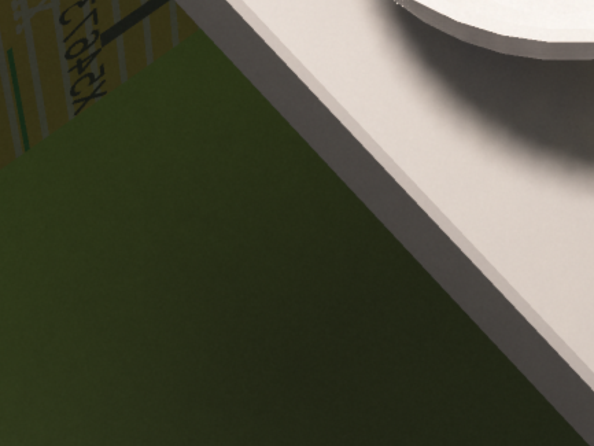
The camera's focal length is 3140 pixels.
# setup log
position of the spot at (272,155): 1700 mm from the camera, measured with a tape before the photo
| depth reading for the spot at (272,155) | 1700 mm |
